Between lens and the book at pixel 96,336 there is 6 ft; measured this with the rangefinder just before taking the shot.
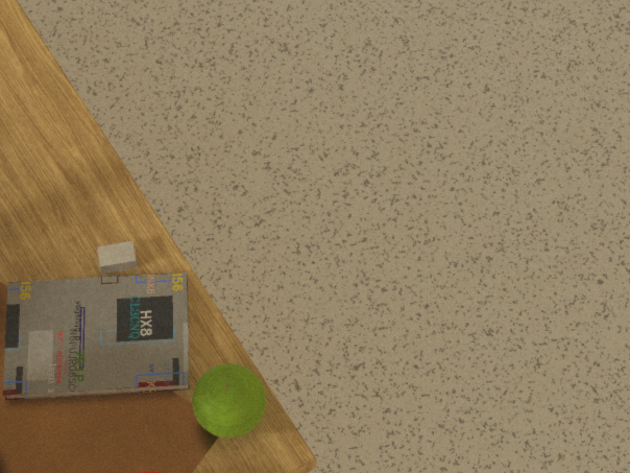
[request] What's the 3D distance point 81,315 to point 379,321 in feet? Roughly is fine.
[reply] 3 ft
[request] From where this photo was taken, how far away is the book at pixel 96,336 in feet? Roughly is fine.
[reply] 6 ft
